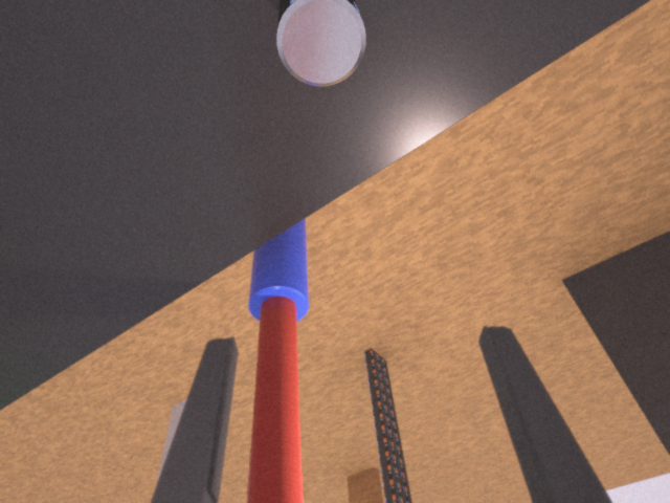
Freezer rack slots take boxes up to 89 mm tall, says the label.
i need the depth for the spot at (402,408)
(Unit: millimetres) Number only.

2567

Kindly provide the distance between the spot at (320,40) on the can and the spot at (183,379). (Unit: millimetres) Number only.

2183

